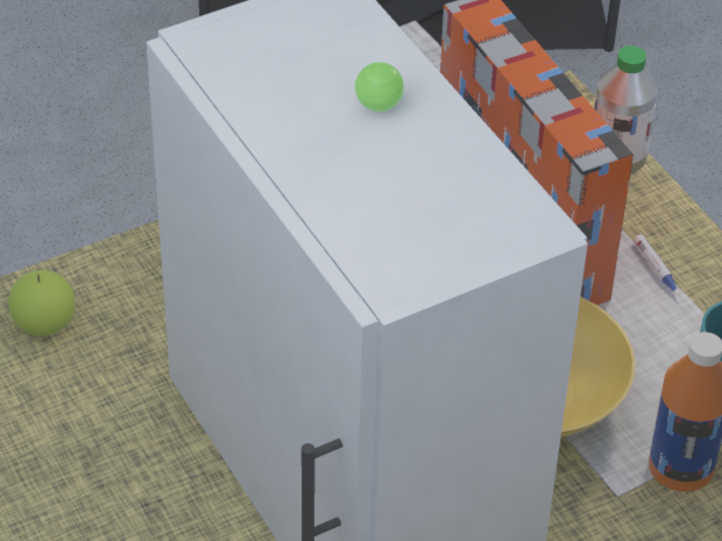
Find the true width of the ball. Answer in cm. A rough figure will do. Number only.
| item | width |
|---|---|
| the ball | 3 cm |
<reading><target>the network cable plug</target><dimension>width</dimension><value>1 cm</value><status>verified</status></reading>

3

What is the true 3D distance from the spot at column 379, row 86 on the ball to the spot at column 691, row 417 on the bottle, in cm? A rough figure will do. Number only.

36

